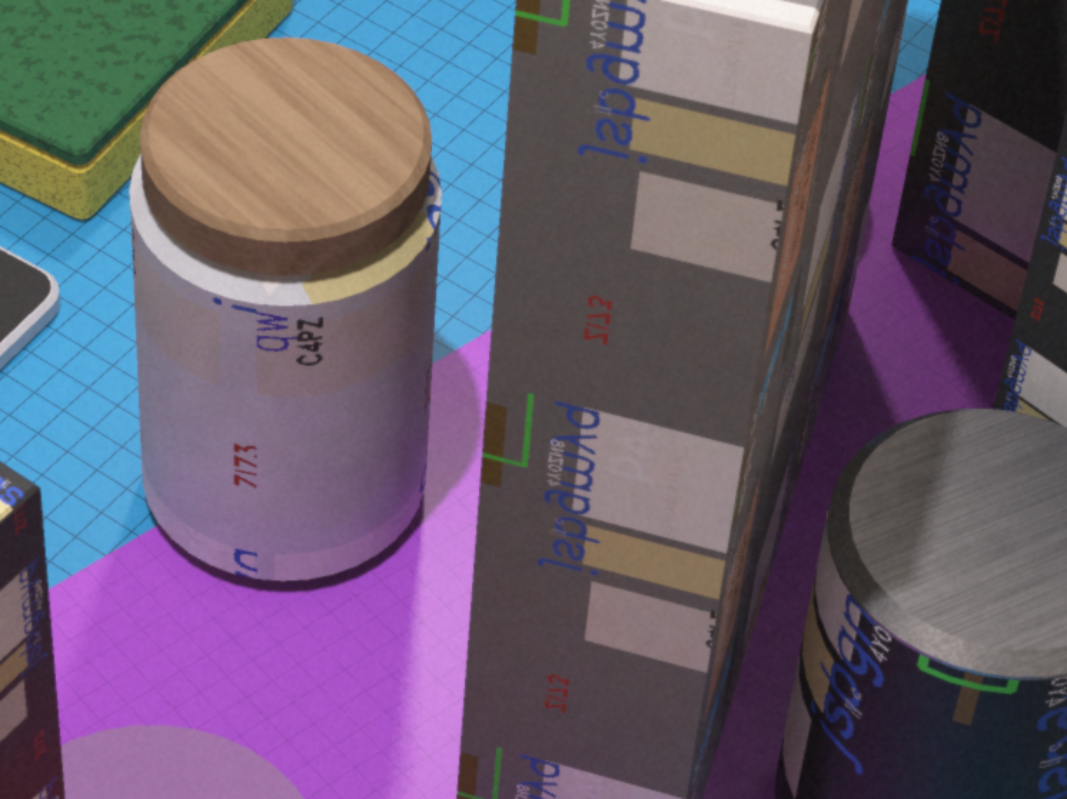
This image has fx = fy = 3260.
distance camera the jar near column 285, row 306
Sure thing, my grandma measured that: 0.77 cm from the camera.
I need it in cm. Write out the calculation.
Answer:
0.77 cm can't be right, so I'll go by the picture.
True size ~ 7.1 cm
Edge pixels: (135, 308), (435, 308)
Size in the image = 435 - 135 = 300 px
Depth = focal length * true size / size in the image = 3260 * 7.1 / 300 = 77.2 cm
